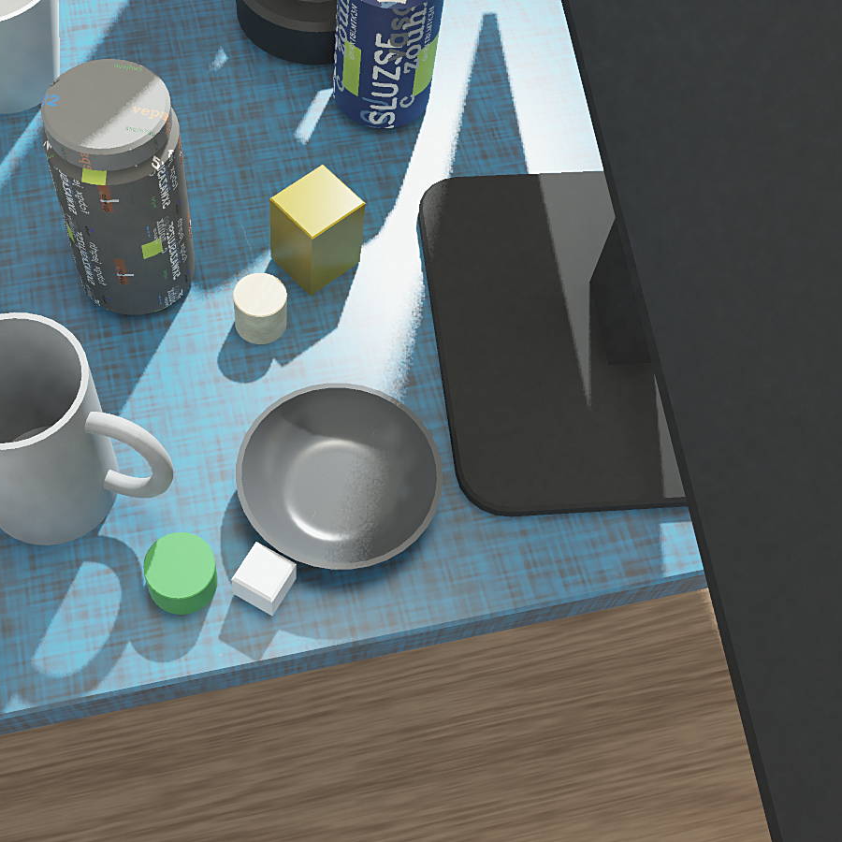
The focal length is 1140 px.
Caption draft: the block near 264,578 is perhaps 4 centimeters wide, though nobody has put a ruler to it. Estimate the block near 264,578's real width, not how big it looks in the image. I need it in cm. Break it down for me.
Distance from the camera ≈ 54.4 cm
Opposite edges: (241, 564), (287, 592)
Size in pixels = sqrt((287 - 241)^2 + (592 - 564)^2) = 54 px
Real size = distance from the camera * size in pixels / focal length = 54.4 * 54 / 1140 = 2.6 cm
